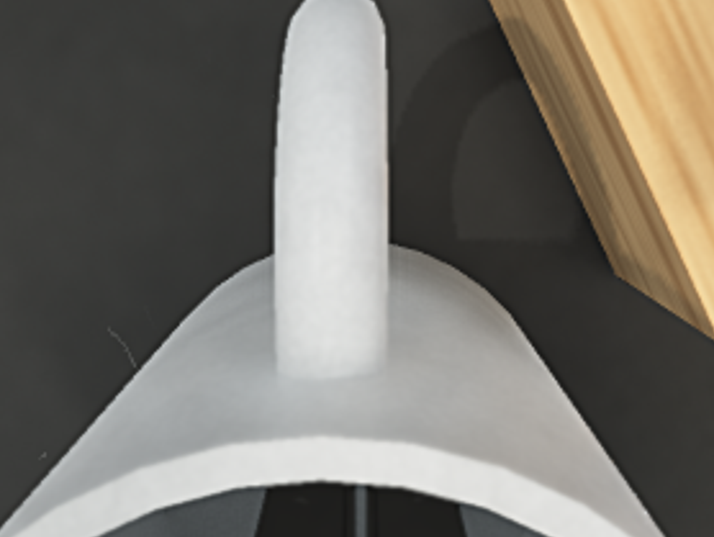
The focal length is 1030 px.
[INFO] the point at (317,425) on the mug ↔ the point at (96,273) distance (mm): 115
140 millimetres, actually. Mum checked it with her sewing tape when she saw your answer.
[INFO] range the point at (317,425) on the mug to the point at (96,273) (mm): 140
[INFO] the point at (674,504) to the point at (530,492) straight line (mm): 152
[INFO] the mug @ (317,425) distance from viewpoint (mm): 93
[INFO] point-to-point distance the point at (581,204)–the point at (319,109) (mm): 124
